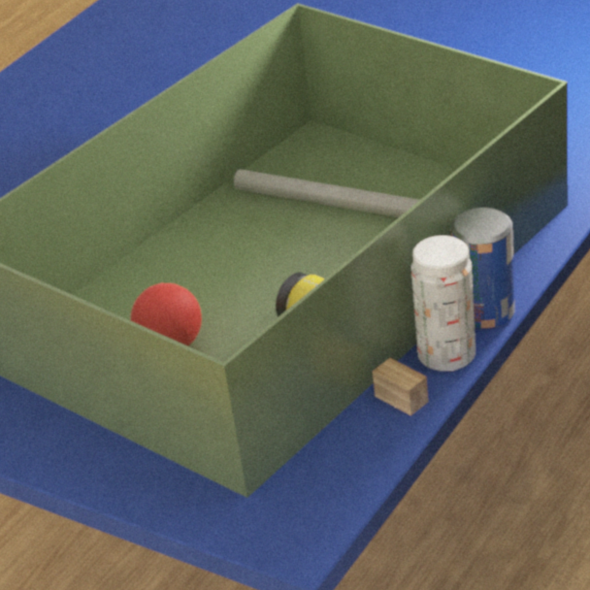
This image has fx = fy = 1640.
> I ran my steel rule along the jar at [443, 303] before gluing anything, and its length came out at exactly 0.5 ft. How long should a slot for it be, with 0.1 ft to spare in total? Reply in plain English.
It works out to 0.6 ft.
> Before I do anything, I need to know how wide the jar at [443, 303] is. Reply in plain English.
0.2 ft
